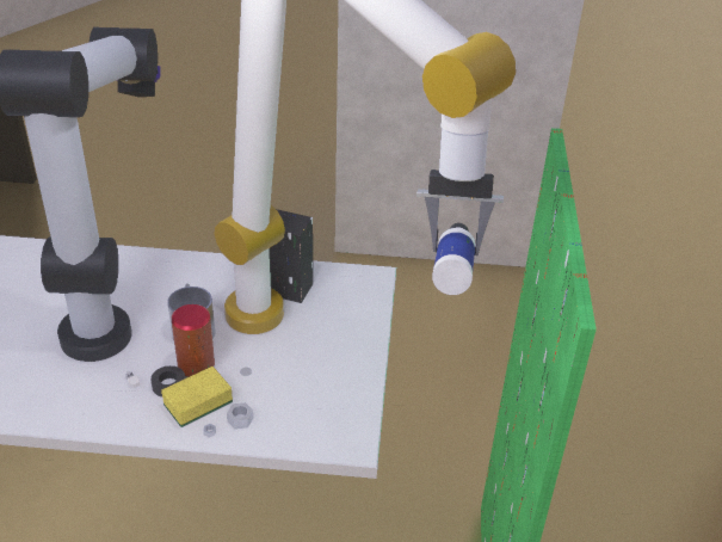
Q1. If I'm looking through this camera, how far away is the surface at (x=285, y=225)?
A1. 166.6 centimetres

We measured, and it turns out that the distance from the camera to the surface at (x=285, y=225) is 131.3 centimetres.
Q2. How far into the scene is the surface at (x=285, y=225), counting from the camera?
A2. 131.3 centimetres

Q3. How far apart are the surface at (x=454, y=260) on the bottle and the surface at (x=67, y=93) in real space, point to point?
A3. 48 centimetres

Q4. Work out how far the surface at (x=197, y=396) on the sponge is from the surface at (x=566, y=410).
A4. 47.8 centimetres

